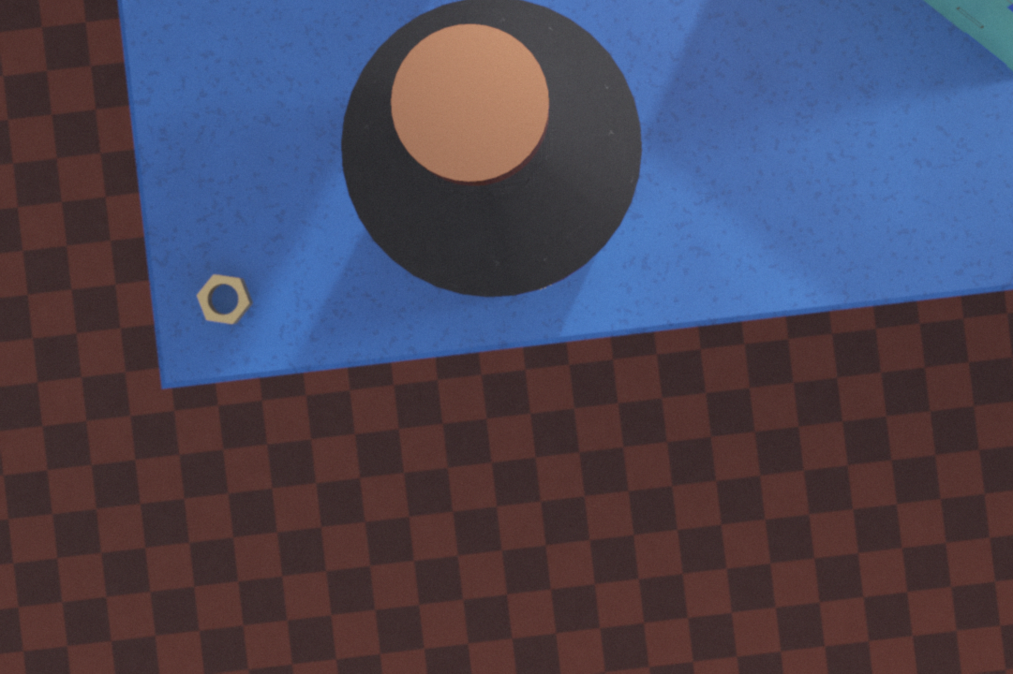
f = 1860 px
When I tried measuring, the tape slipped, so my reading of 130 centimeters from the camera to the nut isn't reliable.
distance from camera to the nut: 64.6 centimeters
